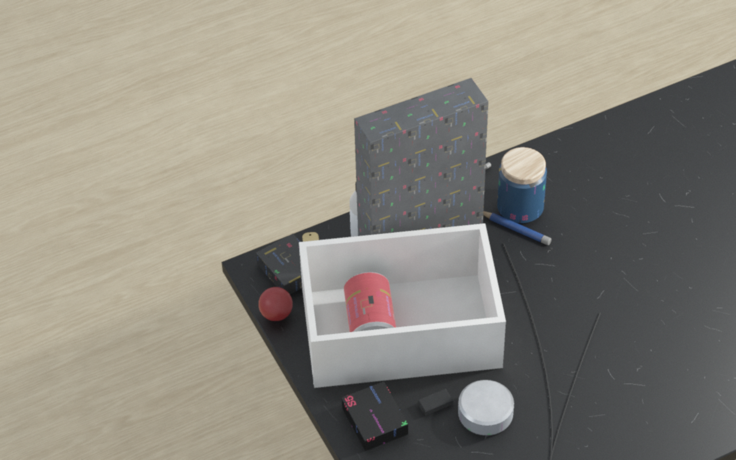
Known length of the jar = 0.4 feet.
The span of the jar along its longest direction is 0.4 feet.
